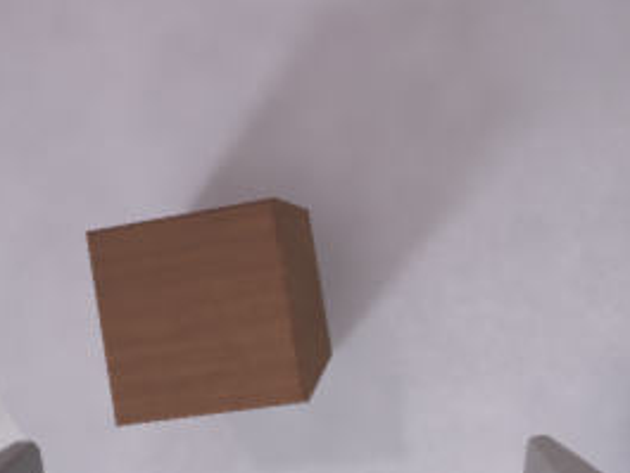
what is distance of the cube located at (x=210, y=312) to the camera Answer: 0.143 meters.
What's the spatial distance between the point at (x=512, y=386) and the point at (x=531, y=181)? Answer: 0.081 meters.
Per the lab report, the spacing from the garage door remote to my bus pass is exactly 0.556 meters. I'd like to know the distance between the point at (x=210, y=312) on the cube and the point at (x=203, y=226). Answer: 0.025 meters.
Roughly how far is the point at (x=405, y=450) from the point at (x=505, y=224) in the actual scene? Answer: 0.1 meters.
